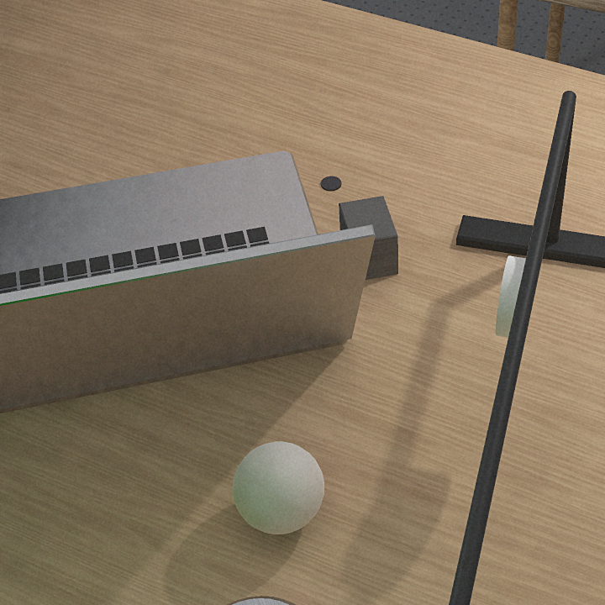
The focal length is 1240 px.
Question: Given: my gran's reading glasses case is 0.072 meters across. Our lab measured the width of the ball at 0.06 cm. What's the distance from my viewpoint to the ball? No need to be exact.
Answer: ~0.82 meters.

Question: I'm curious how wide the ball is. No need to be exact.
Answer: I think there's been a mix-up: it looks like 0.06 meters, not 0.06 cm.

